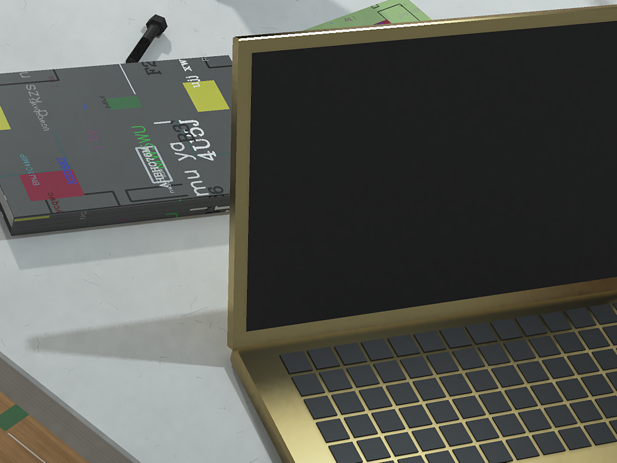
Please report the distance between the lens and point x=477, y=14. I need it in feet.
around 5.6 ft
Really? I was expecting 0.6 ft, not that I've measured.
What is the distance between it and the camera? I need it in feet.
around 5.6 ft
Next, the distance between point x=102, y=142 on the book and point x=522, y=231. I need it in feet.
around 0.9 ft
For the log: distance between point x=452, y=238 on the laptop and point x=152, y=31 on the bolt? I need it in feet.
around 1 ft
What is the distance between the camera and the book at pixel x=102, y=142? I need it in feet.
around 4.9 ft
